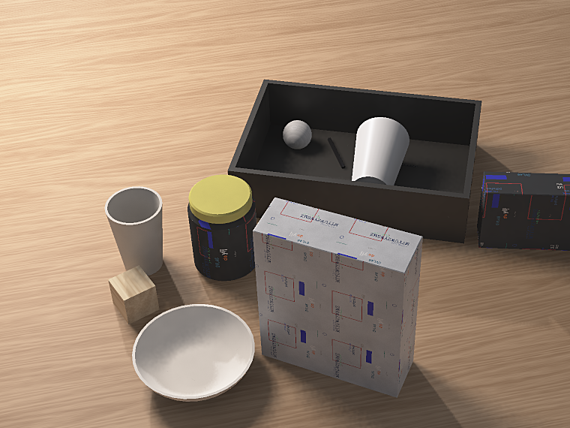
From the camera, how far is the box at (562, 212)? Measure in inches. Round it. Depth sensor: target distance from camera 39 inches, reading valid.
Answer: 39 inches
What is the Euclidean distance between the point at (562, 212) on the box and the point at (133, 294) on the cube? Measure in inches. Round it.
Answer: 16 inches
